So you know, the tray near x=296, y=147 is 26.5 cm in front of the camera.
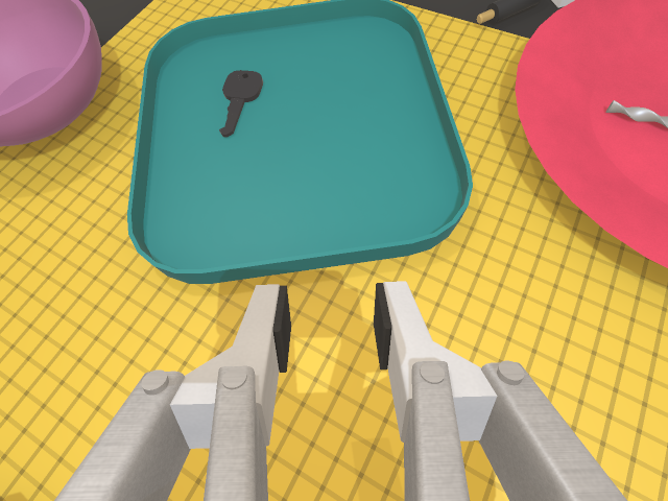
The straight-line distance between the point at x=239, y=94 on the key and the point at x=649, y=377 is 31.7 cm.
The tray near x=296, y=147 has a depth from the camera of 26.5 cm.
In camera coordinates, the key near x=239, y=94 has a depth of 28.4 cm.
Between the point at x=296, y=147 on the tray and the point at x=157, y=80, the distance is 13.9 cm.
